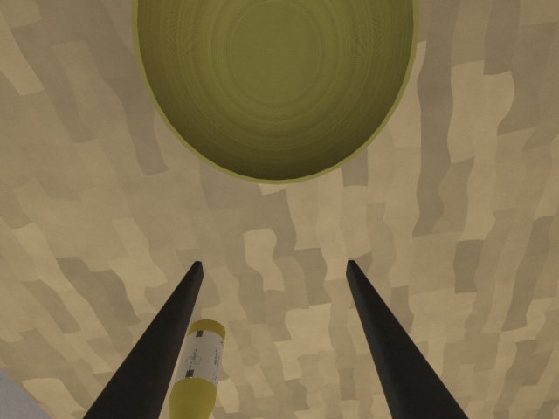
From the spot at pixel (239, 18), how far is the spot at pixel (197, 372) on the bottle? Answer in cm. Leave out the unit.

29.5

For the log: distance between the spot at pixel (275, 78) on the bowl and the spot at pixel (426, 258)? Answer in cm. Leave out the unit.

23

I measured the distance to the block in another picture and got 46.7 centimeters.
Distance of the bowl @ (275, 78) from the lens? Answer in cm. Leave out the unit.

21

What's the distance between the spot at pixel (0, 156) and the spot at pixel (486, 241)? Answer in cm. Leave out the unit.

44.4

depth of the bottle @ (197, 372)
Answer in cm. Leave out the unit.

27.1

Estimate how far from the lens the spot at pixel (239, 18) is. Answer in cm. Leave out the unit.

19.2

